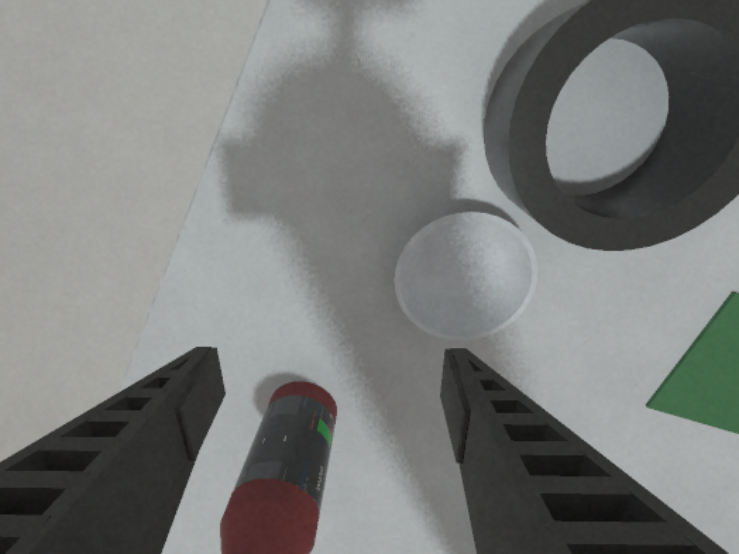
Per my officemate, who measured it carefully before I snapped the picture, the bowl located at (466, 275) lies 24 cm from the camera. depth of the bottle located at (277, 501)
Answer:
19.9 cm
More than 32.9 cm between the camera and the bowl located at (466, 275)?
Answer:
No
